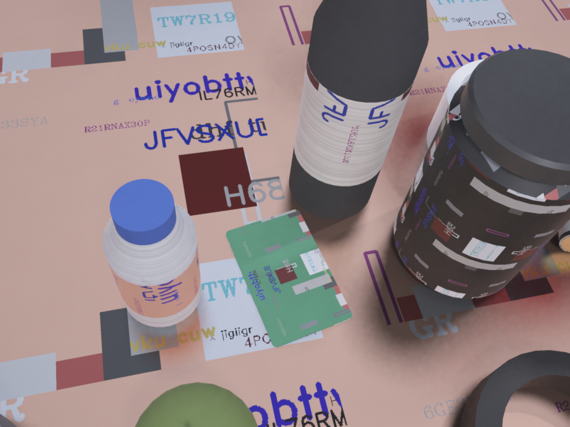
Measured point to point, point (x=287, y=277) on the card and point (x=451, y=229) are 109 millimeters apart.
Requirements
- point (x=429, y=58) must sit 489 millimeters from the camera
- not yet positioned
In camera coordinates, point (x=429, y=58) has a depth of 484 millimeters.
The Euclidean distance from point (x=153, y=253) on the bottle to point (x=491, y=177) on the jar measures 166 millimeters.
